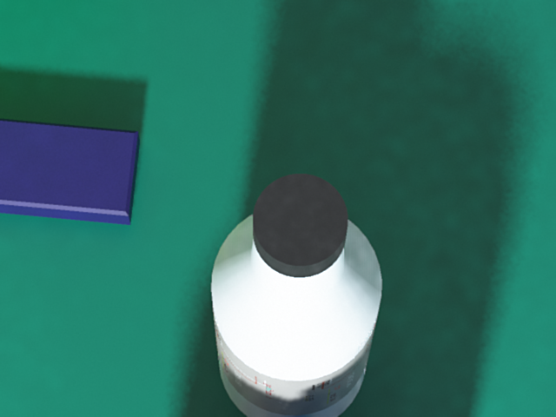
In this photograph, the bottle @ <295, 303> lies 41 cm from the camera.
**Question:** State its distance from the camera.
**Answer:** 41 cm

